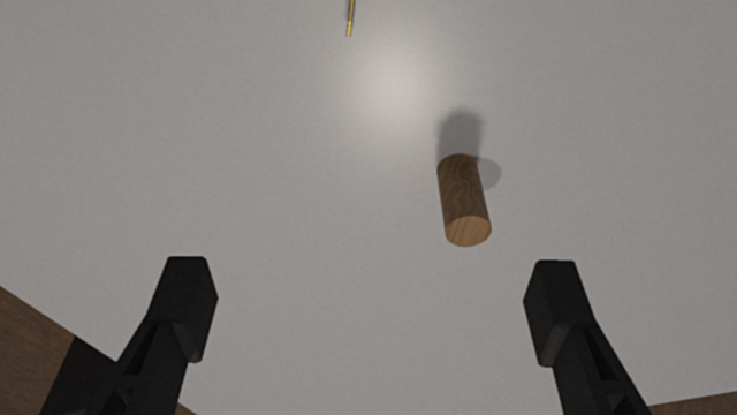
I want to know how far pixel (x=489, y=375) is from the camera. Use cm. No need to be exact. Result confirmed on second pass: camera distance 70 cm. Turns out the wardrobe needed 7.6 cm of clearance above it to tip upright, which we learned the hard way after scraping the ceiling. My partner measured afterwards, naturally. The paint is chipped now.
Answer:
70 cm
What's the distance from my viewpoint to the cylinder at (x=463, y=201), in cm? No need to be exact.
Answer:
39 cm
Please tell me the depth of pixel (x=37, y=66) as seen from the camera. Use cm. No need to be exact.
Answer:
38 cm
